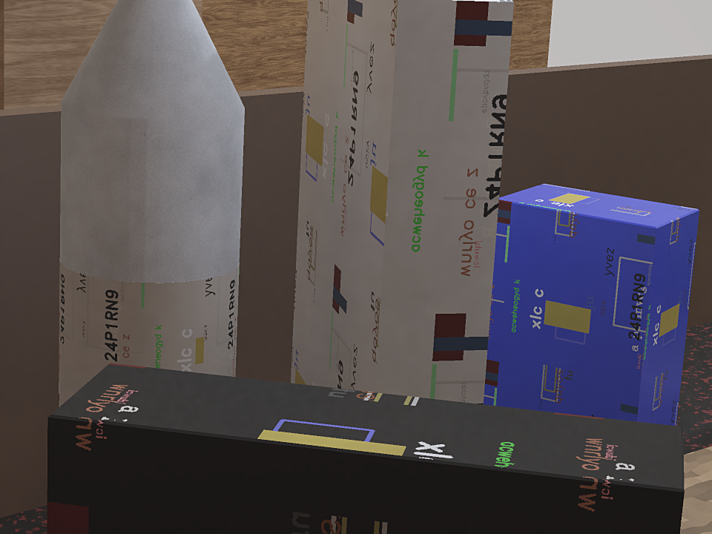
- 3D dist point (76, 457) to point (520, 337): 41cm.
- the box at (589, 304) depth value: 87cm.
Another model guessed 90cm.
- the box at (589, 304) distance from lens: 87cm.
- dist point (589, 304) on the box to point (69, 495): 41cm.
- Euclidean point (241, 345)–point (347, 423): 61cm.
